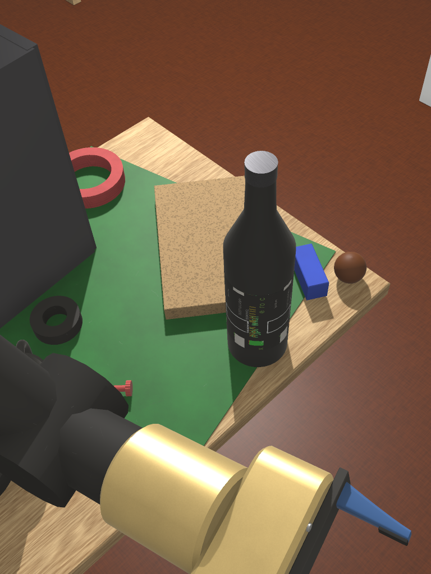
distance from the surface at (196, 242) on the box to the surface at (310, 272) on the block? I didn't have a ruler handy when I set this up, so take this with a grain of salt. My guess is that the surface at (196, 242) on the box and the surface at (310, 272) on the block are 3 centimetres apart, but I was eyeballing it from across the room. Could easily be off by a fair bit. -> Somewhere around 16.5 centimetres.
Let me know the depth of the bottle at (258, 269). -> It's 63.9 centimetres away.
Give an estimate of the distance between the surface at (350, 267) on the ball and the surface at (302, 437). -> I get 92.5 centimetres.
